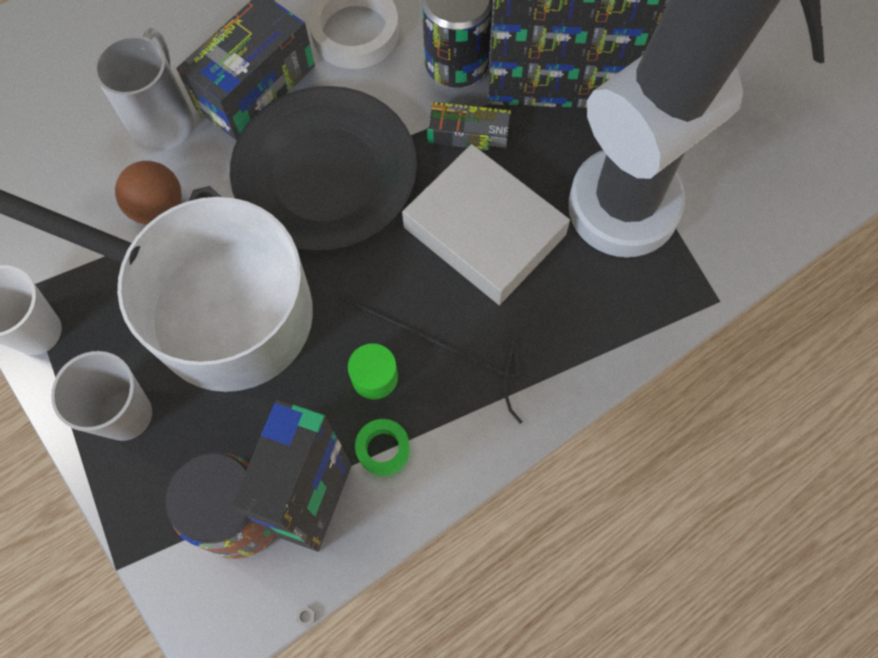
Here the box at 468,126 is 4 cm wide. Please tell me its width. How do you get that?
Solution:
True span = 4.0 cm (given)
There's nothing to calculate: the width is 4.0 cm.
